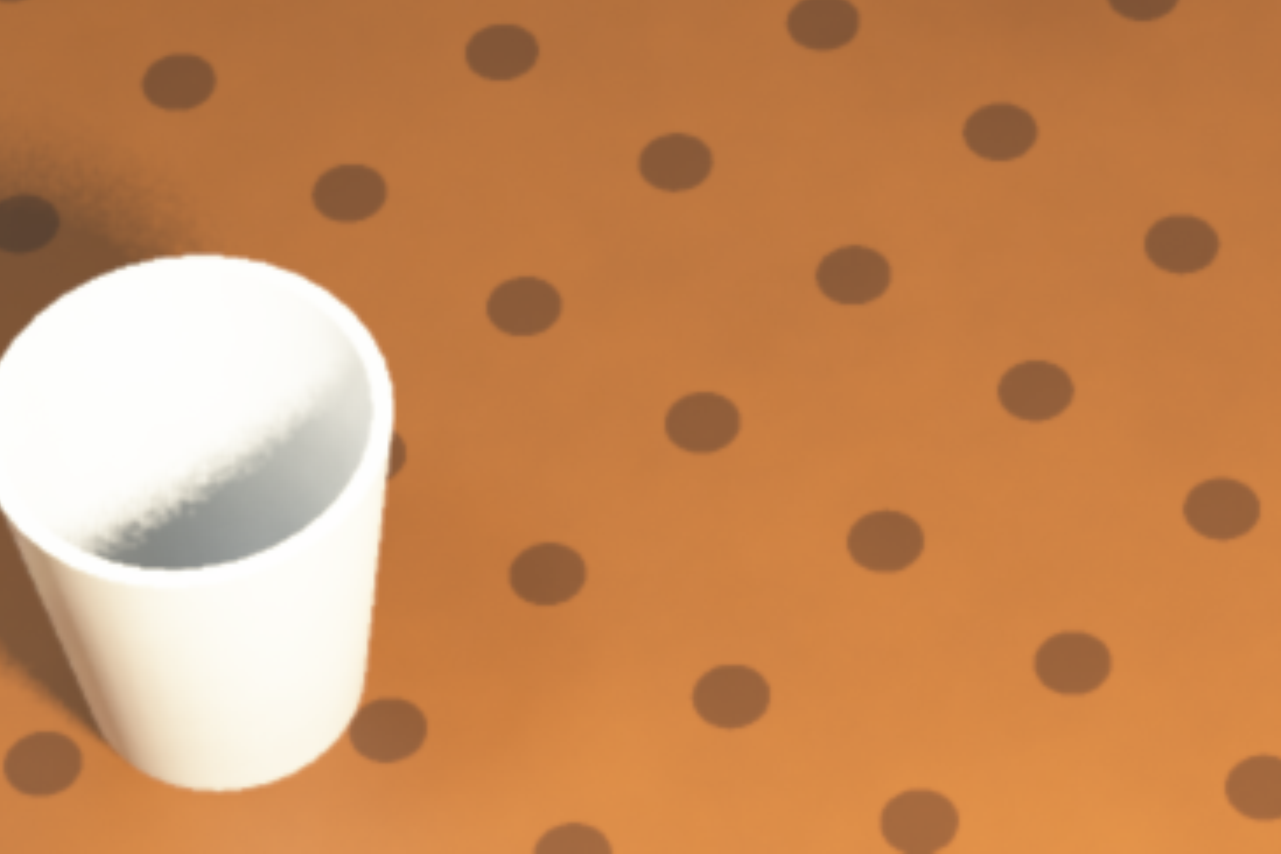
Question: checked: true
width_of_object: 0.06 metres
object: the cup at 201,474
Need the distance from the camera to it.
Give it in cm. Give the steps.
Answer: Physical size ≈ 6.0 cm (as stated)
Endpoints: (2, 501), (375, 541)
Size in the image = √((375 - 2)² + (541 - 501)²) = 375 px
Focal length ≈ 8260 px
Distance from the camera = focal length · physical size / size in the image = 8260 · 6.0 / 375 = 132.2 cm
